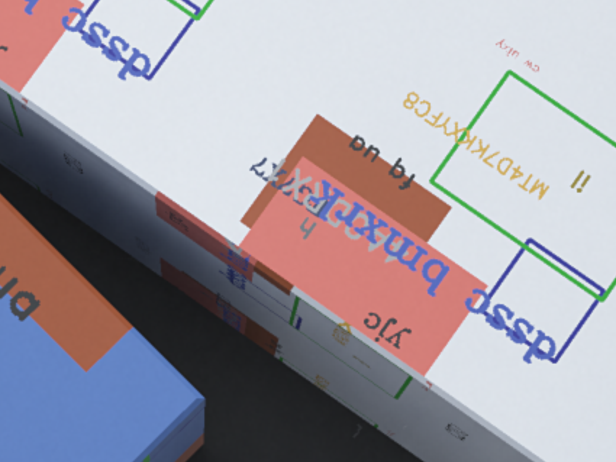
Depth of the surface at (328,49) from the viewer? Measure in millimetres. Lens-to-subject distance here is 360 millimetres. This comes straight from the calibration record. 360 millimetres.
